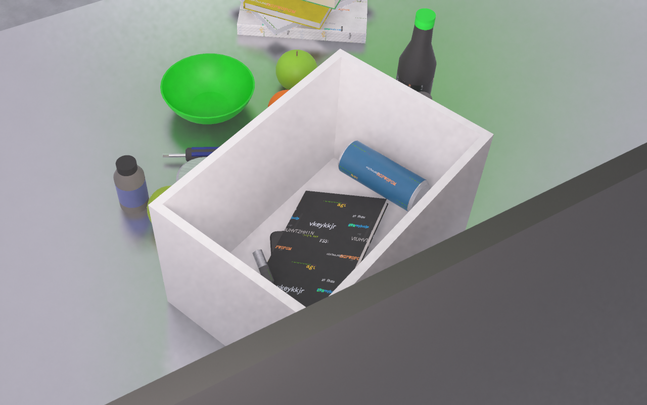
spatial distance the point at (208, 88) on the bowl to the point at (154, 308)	44 centimetres
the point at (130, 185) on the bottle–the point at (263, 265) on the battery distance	24 centimetres
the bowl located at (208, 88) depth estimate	142 centimetres
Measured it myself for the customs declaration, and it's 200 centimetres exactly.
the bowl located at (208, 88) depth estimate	200 centimetres
